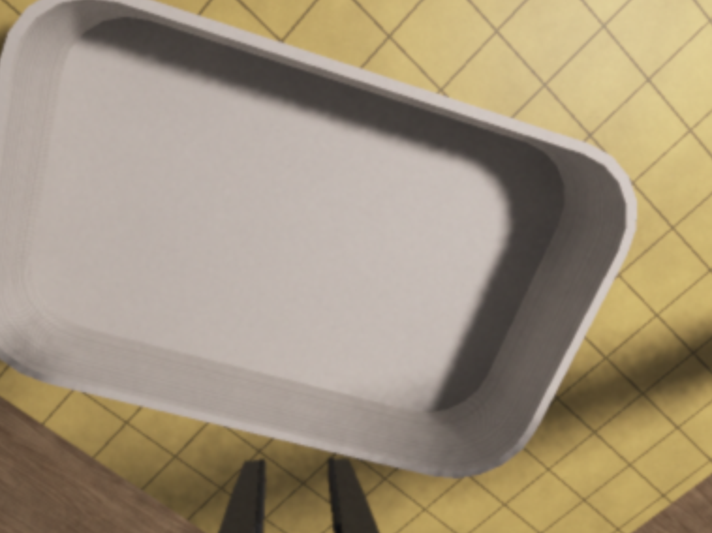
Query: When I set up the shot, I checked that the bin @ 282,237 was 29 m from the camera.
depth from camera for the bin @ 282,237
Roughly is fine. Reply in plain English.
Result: That 29 m doesn't fit this picture. I'd estimate 29 cm.
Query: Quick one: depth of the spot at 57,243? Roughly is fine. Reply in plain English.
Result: Depth: 27 cm.
